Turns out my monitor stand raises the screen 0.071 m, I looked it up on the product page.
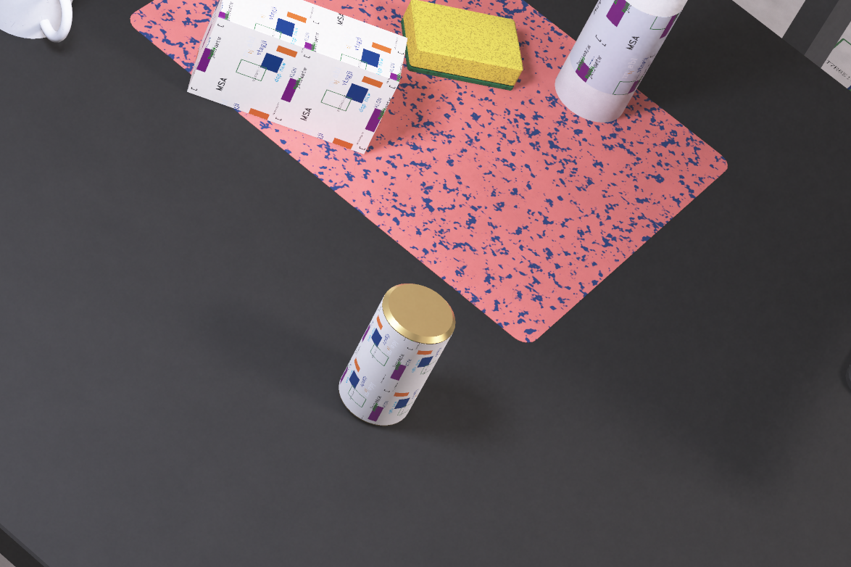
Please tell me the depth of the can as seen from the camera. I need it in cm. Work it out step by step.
Physical size ≈ 6.5 cm
Edge pixels: (363, 336), (429, 373)
Size in pixels = sqrt((429 - 363)^2 + (373 - 336)^2) = 76 px
Focal length ≈ 2760 px
Depth = focal length * physical size / size in pixels = 2760 * 6.5 / 76 = 236.1 cm
